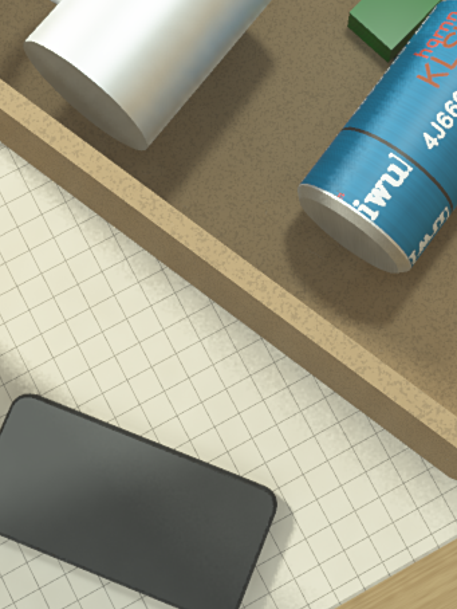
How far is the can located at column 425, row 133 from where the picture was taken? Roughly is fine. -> The depth is 0.4 m.
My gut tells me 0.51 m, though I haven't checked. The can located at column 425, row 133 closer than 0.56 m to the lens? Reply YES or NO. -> YES
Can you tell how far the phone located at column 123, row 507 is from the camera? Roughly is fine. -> Estimated at 0.45 m.
